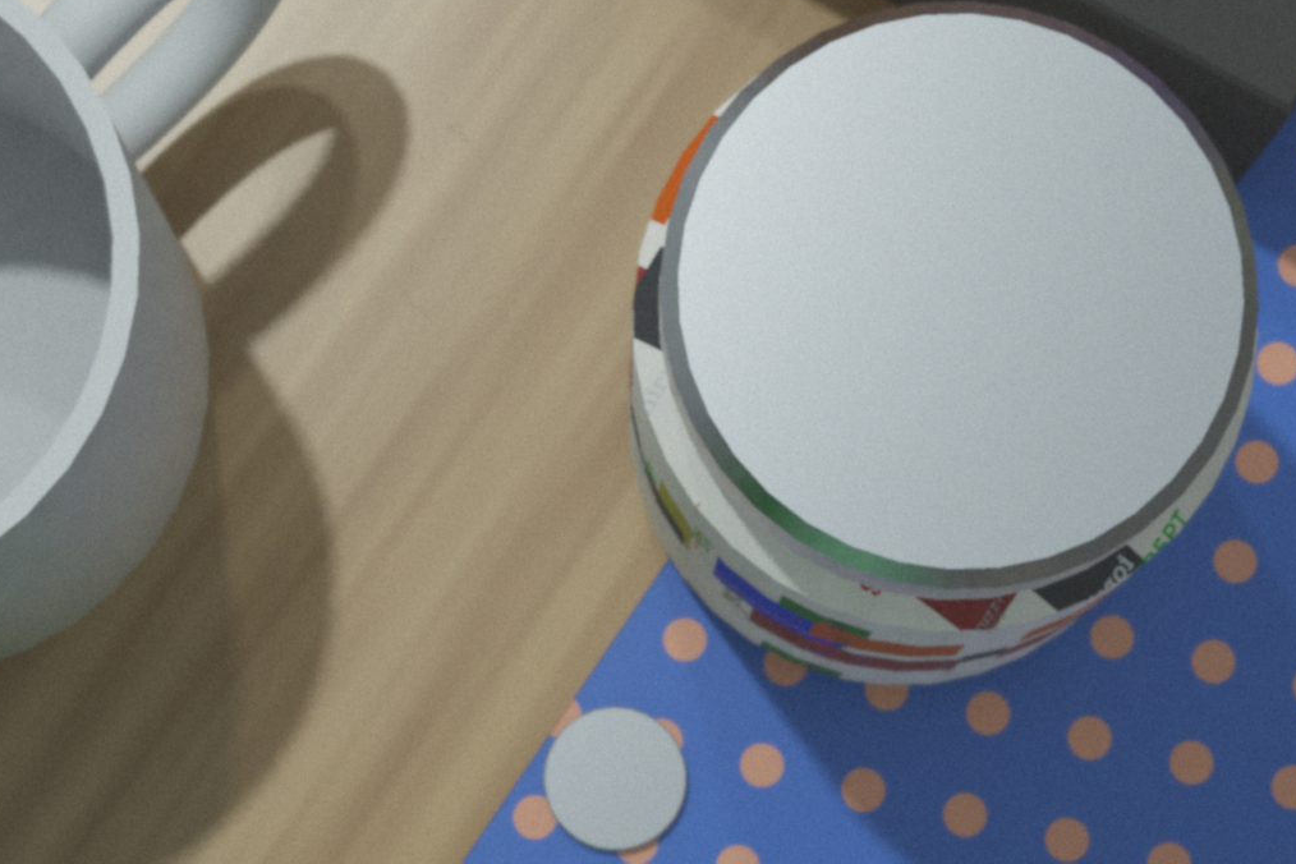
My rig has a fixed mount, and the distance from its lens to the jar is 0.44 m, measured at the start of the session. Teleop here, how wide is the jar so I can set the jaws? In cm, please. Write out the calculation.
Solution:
Depth ≈ 44.0 cm, as given
Edges: (726, 104), (1134, 570)
Apparent size = √((1134 − 726)² + (570 − 104)²) = 619 px
Focal length ≈ 3890 px
True size = depth × apparent size / focal length = 44.0 × 619 / 3890 = 7.0 cm
